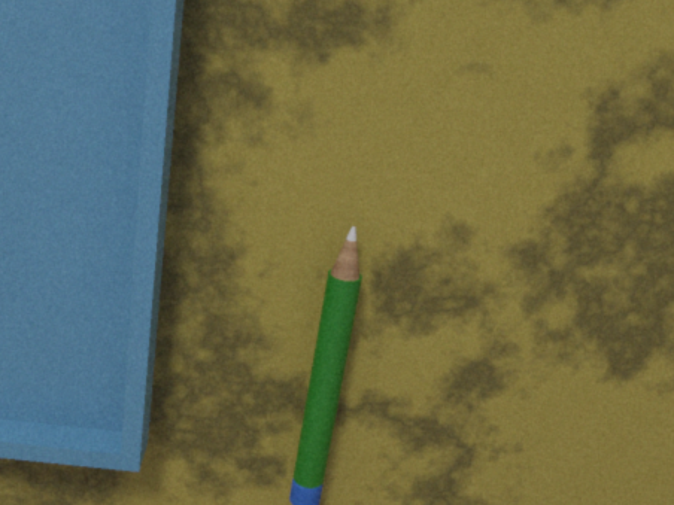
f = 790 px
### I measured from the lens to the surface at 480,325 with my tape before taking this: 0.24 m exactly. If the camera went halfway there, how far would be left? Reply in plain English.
It works out to 0.12 m.

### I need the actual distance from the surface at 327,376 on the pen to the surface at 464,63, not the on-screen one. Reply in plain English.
I get 0.097 m.

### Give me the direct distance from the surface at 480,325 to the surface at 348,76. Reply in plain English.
I get 0.085 m.

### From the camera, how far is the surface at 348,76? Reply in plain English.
0.21 m.

